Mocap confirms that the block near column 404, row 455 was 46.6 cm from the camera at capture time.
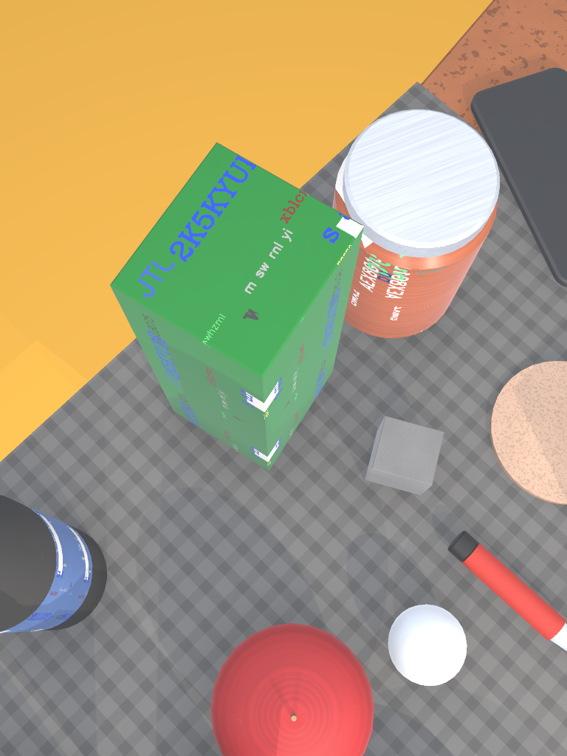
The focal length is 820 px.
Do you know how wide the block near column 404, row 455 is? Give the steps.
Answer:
Distance = 46.6 cm (given)
Endpoints: (373, 447), (436, 464)
Span in the image = sqrt((436 - 373)^2 + (464 - 447)^2) = 65 px
Physical span = distance * span in the image / focal length = 46.6 * 65 / 820 = 3.7 cm
